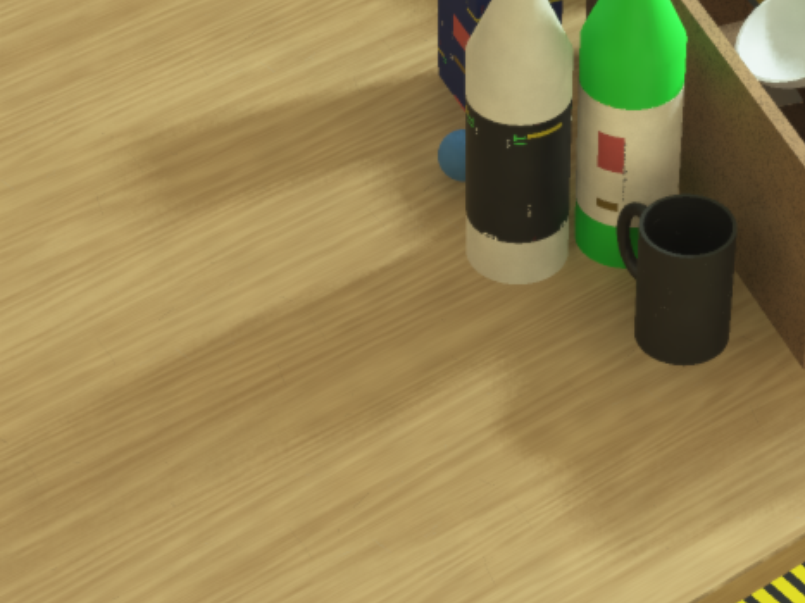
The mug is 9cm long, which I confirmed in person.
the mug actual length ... 9cm
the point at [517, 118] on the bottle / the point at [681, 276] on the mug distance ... 12cm
